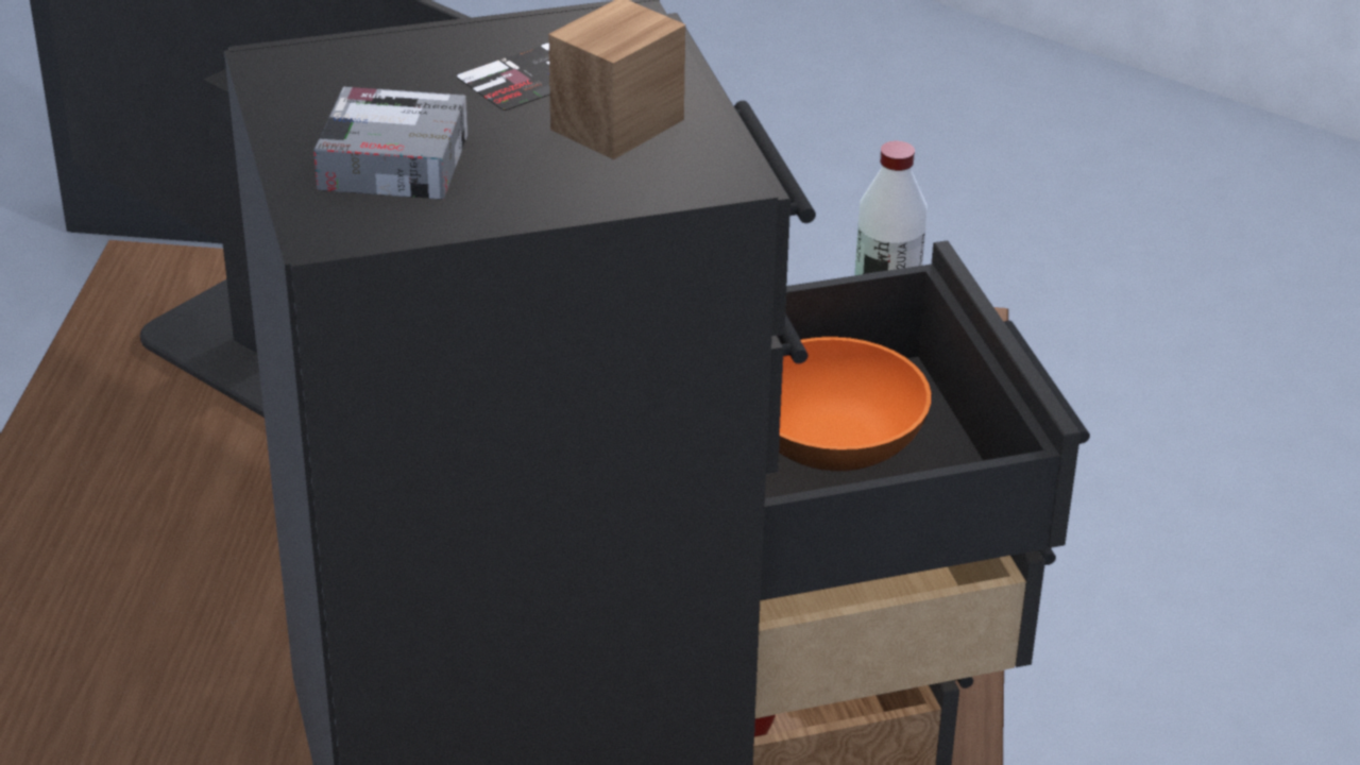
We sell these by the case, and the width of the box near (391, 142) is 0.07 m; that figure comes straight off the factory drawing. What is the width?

0.07 m.

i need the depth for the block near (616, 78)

1.21 m.

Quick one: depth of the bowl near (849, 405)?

1.52 m.

